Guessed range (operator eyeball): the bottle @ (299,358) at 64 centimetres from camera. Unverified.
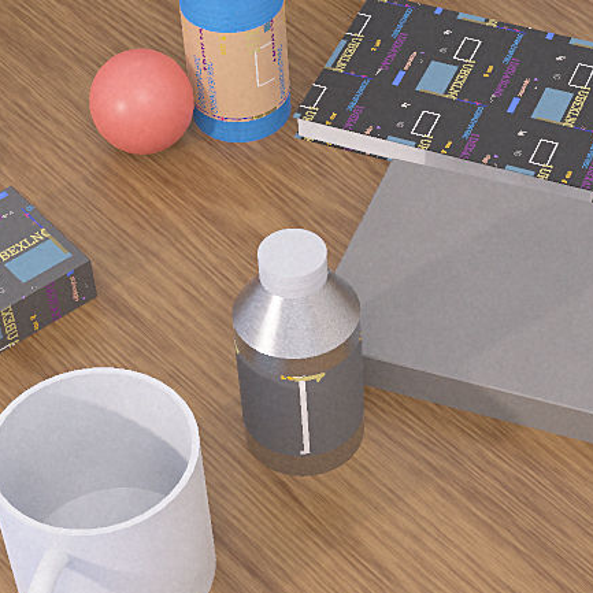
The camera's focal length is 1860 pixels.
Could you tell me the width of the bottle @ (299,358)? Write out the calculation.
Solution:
Distance from the camera ~ 83.2 cm
Edges: (235, 358), (361, 346)
Apparent size = sqrt((361 - 235)**2 + (358 - 346)**2) = 127 px
Actual size = distance from the camera * apparent size / focal length = 83.2 * 127 / 1860 = 5.7 cm
